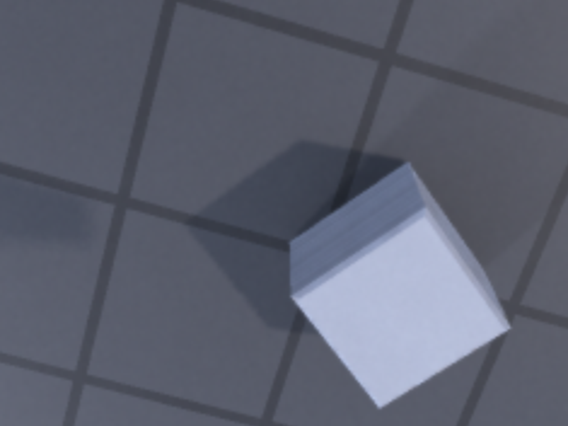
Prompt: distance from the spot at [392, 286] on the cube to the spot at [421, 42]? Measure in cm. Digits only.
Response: 5

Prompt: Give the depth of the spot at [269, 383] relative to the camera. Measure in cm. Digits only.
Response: 23

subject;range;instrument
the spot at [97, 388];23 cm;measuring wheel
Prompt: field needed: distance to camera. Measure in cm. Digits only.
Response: 23

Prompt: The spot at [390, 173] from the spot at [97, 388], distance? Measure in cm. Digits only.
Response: 8.2

